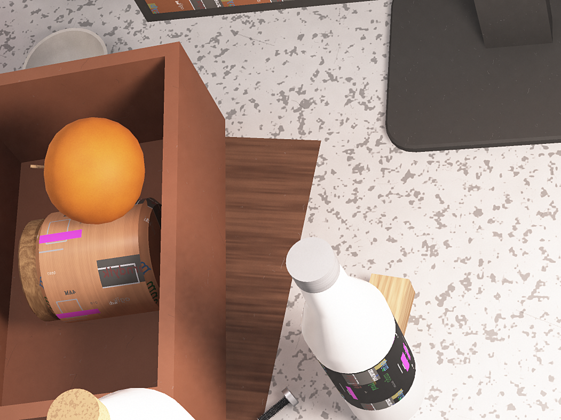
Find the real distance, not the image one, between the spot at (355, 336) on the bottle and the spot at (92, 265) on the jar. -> 254 millimeters
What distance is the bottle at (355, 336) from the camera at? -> 870 millimeters
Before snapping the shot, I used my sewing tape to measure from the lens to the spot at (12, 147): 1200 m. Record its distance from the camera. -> Roughly 1180 millimeters. The 1200 m figure must have the wrong number or unit.
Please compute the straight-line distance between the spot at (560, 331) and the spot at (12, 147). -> 498 millimeters
